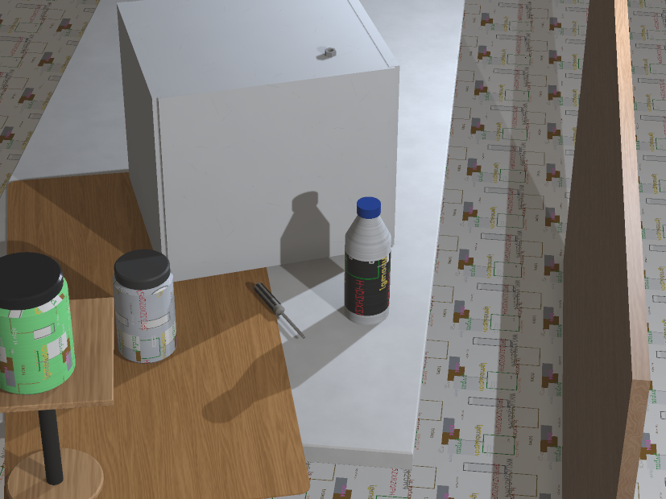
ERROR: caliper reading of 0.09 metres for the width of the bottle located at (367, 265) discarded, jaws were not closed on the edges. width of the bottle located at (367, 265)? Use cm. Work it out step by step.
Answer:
Depth: about 210.6 cm
Edges: (344, 260), (389, 261)
Apparent size = sqrt((389 - 344)^2 + (261 - 260)^2) = 45 px
Focal length: about 1690 px
True size = depth * apparent size / focal length = 210.6 * 45 / 1690 = 5.6 cm
